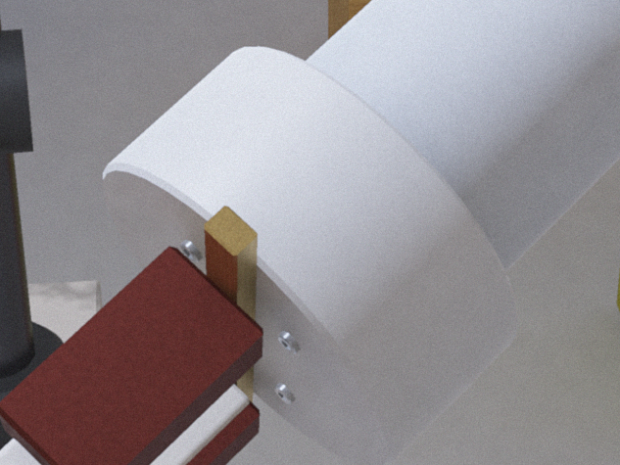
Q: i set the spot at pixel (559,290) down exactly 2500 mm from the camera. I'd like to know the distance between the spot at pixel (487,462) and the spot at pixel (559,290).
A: 368 mm
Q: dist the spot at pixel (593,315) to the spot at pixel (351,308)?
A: 2126 mm
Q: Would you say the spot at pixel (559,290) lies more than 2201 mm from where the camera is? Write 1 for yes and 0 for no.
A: 1
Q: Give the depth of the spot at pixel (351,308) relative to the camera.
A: 356 mm
